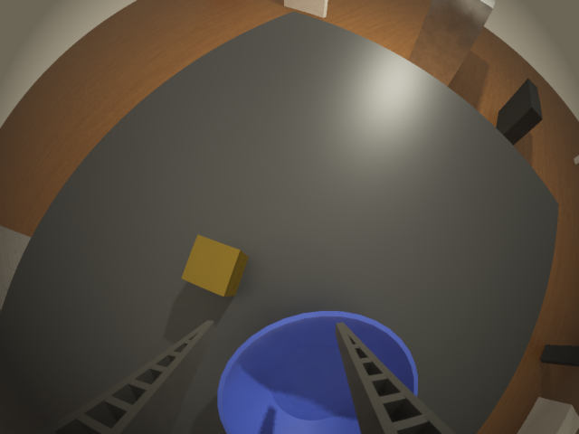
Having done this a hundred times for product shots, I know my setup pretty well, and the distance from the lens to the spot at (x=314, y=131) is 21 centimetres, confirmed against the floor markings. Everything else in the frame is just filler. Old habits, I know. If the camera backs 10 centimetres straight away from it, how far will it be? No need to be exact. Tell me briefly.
It works out to 31 centimetres.
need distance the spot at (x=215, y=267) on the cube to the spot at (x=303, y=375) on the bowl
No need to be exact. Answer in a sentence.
A straight line from the spot at (x=215, y=267) on the cube to the spot at (x=303, y=375) on the bowl would be 10 centimetres long.
